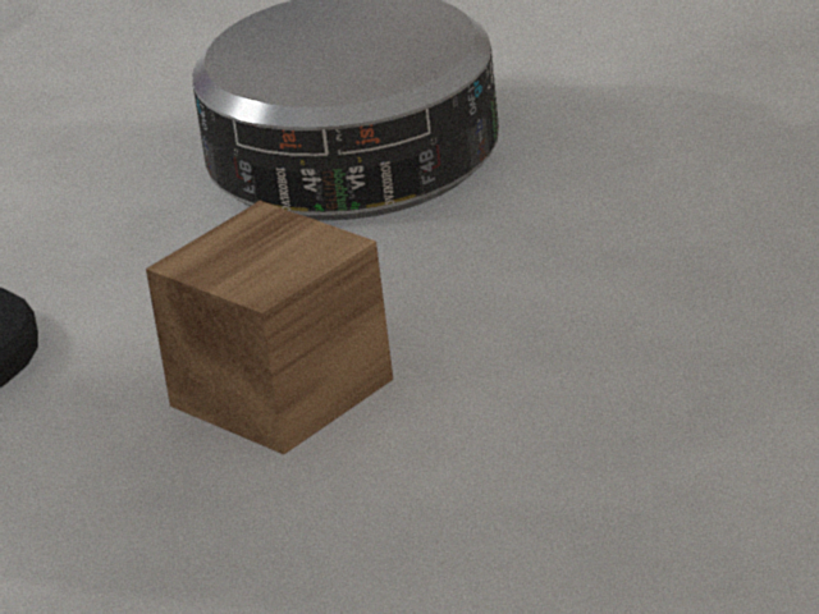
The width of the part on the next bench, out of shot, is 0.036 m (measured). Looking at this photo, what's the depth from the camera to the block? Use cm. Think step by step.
Actual size ≈ 5.5 cm
Opposite edges: (160, 347), (385, 307)
Apparent size = √((385 − 160)² + (347 − 307)²) = 229 px
Focal length ≈ 2570 px
Depth = focal length × actual size / apparent size = 2570 × 5.5 / 229 = 61.7 cm
